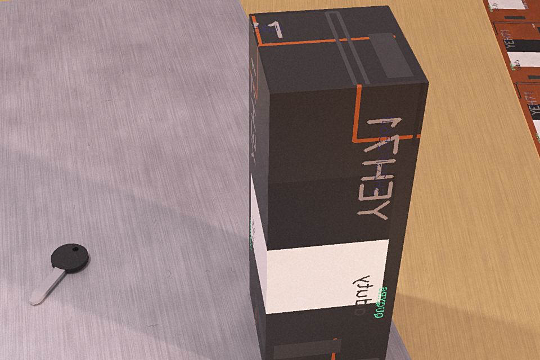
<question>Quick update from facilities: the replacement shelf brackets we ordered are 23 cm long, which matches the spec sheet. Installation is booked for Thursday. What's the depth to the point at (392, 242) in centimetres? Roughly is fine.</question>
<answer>41 cm.</answer>
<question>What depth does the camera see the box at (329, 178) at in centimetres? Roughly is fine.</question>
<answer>38 cm.</answer>
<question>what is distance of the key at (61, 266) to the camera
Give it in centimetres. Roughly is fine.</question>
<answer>52 cm.</answer>
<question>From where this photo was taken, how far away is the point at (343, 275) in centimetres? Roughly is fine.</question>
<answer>42 cm.</answer>
